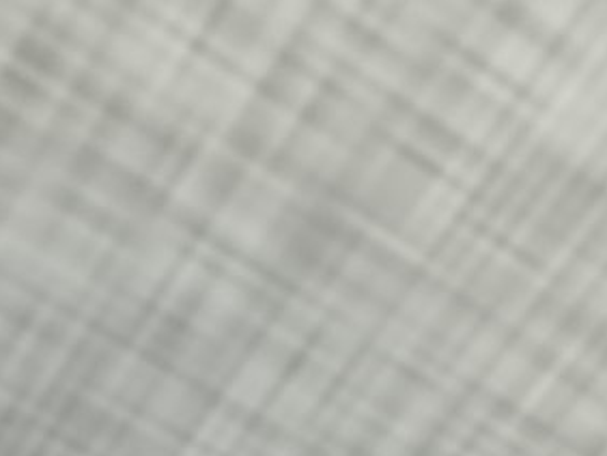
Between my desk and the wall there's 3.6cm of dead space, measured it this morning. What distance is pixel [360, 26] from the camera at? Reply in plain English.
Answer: Seen from the camera, pixel [360, 26] lies at a depth of 10.3cm.
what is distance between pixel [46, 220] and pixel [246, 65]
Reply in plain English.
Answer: Taking depth into account, pixel [46, 220] and pixel [246, 65] are 2.6cm apart.
